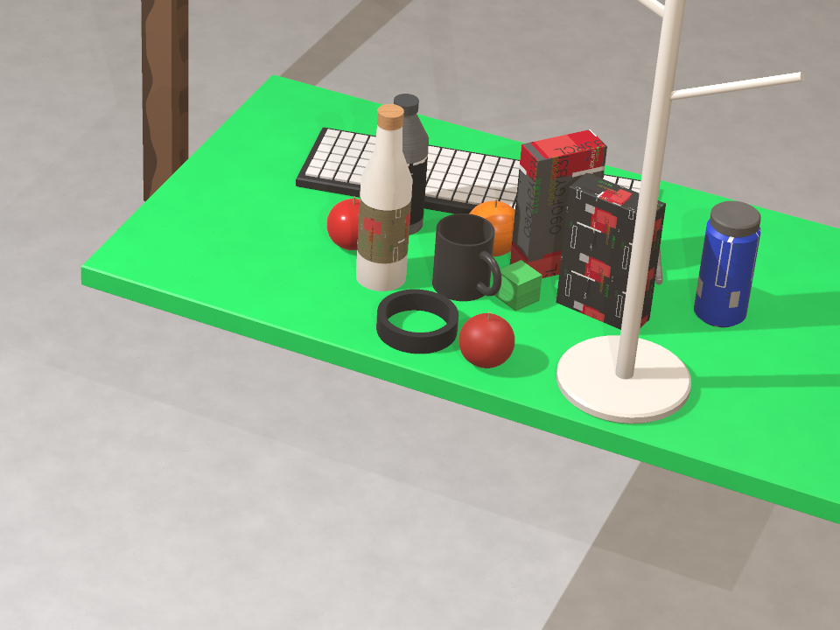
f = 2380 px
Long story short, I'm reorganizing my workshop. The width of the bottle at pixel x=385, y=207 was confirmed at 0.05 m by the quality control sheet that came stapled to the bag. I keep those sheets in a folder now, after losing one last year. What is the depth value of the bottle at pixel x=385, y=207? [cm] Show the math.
Physical size = 5.0 cm (given)
Edge pixels: (359, 196), (410, 199)
Size in the image = √((410 - 359)² + (199 - 196)²) = 51 px
Depth = focal length × physical size / size in the image = 2380 × 5.0 / 51 = 233.3 cm
